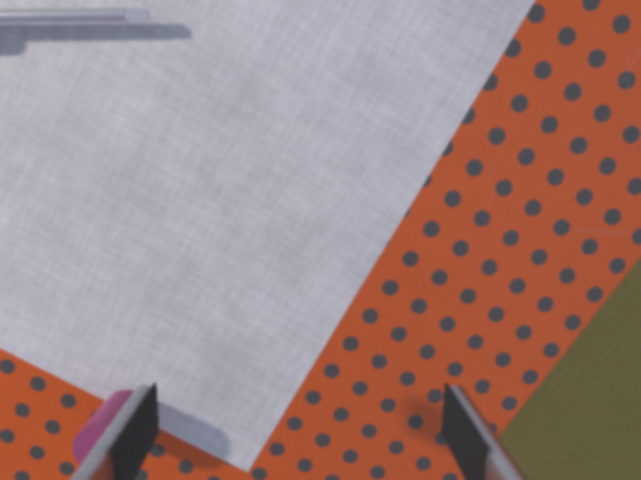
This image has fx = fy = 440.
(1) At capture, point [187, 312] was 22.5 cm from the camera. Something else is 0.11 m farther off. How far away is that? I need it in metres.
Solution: 0.335 m.
